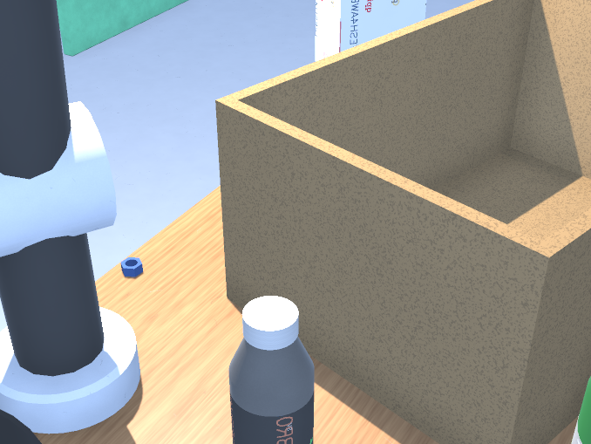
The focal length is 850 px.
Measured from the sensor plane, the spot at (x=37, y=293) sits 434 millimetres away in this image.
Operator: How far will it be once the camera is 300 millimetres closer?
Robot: 134 millimetres
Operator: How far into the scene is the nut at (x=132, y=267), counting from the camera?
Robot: 590 millimetres
